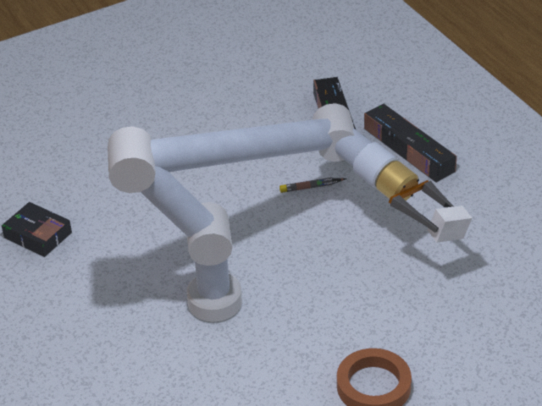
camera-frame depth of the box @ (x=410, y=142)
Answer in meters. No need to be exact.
2.3 m

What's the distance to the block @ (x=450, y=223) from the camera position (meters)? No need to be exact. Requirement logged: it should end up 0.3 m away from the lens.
2 m

